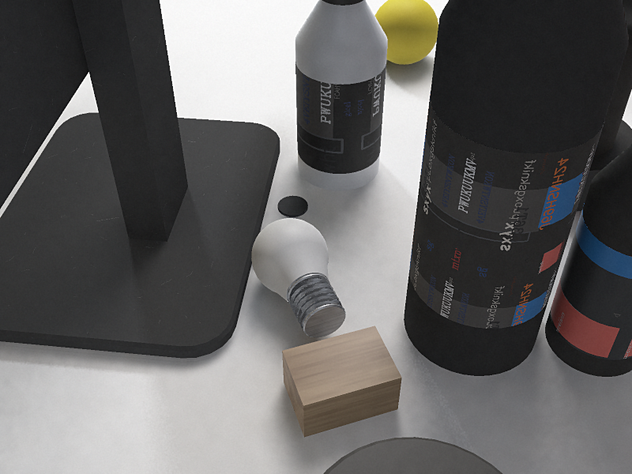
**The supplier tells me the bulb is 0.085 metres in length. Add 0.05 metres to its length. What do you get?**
0.135 metres.

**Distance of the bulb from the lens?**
0.499 metres.

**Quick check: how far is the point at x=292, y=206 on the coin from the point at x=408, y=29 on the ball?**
0.24 metres.

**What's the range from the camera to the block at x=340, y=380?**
0.447 metres.

